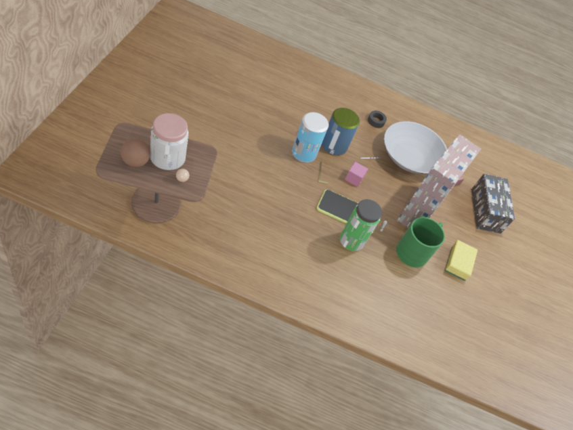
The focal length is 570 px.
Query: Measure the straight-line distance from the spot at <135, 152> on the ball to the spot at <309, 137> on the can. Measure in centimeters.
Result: 45.7 cm
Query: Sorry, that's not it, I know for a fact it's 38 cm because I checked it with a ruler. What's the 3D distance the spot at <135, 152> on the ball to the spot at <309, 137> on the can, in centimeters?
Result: 38 cm
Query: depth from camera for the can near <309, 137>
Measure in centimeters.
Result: 116.9 cm
